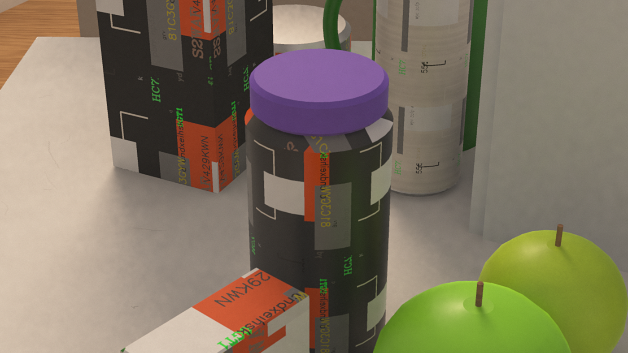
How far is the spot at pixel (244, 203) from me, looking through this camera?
0.616 m.

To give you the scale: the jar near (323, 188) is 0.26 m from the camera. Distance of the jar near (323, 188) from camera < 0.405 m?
Yes.

